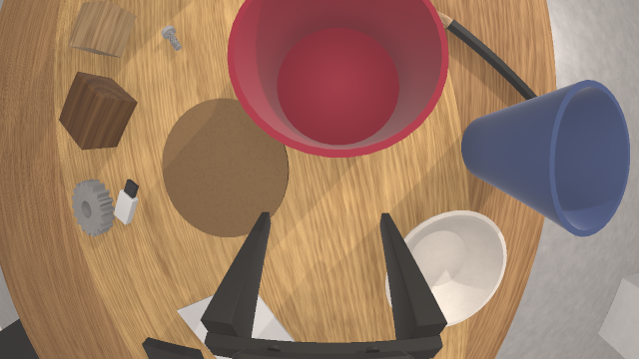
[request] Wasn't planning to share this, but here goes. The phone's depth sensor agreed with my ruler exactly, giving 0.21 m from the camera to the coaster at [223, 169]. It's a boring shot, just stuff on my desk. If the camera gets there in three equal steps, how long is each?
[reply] 0.07 m
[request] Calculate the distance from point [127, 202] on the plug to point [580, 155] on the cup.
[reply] 0.367 m
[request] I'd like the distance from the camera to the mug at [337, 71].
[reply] 0.193 m
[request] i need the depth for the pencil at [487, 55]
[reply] 0.176 m
